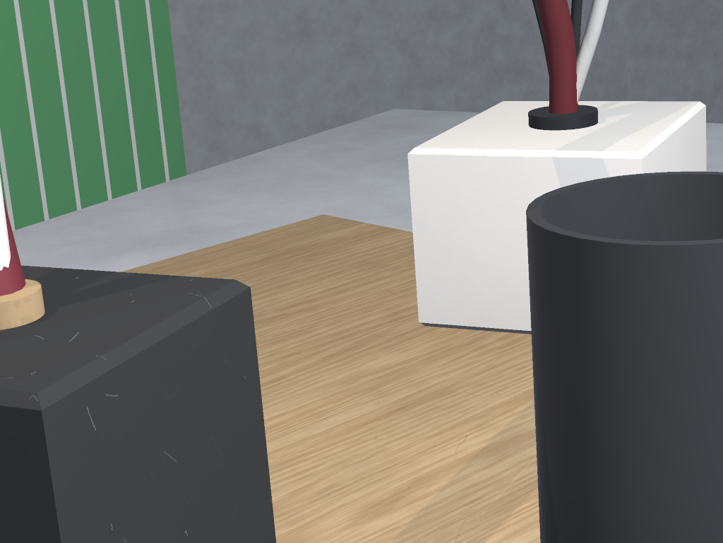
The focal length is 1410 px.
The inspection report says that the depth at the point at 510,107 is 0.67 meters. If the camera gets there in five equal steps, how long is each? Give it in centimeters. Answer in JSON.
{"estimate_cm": 13.4}
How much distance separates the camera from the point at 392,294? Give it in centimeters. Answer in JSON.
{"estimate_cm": 66.5}
